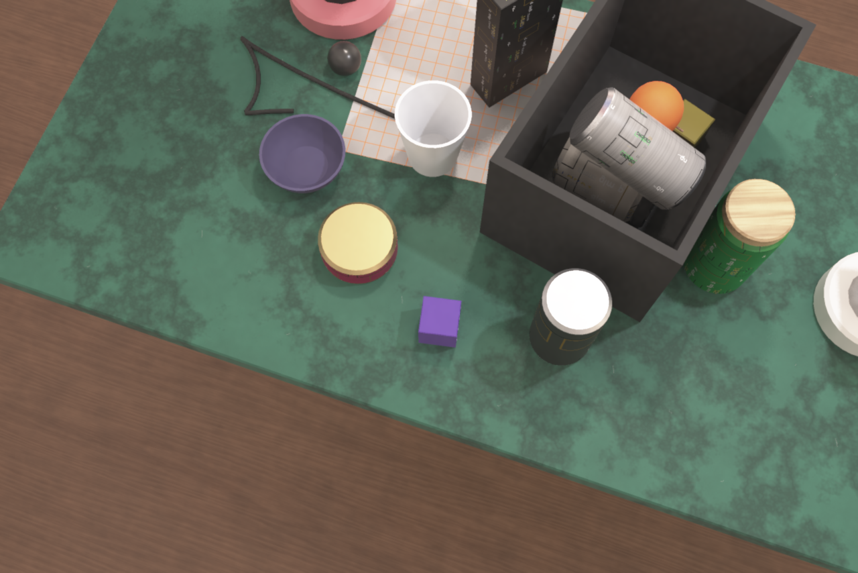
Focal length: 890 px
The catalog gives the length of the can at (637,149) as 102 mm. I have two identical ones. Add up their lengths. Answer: 204 mm.
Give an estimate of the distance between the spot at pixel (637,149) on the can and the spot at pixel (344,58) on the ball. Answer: About 289 mm.
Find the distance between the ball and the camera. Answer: About 793 mm.
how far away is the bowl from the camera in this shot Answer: About 789 mm.
